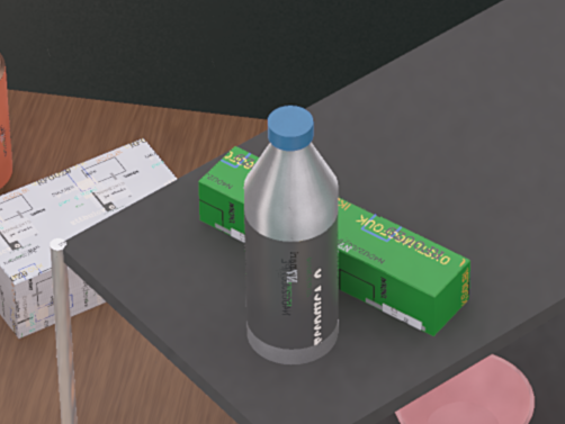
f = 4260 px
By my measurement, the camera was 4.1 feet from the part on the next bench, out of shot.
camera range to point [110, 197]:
11.1 feet
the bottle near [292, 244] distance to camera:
9.3 feet
